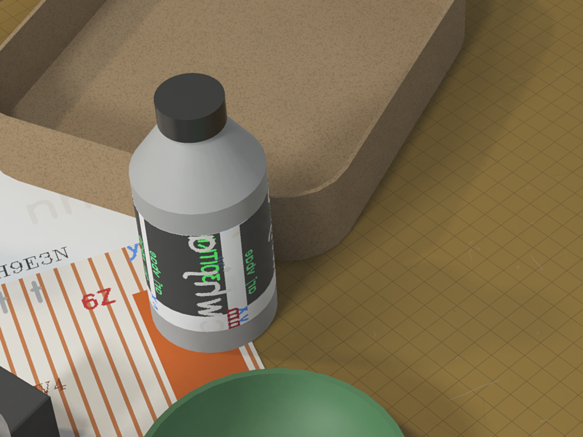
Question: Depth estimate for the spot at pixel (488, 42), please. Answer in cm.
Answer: 91 centimeters

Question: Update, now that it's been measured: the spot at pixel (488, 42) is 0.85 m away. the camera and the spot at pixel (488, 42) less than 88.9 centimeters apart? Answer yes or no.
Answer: yes

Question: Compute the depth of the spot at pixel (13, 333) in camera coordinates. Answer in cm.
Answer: 72.3 centimeters

